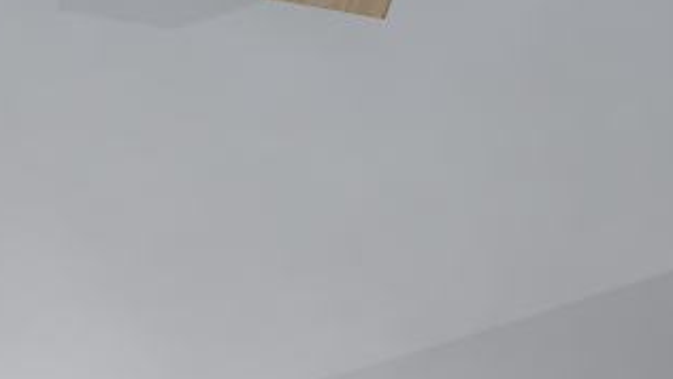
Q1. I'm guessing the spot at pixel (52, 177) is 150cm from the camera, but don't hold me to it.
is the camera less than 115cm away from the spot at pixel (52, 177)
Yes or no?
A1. yes

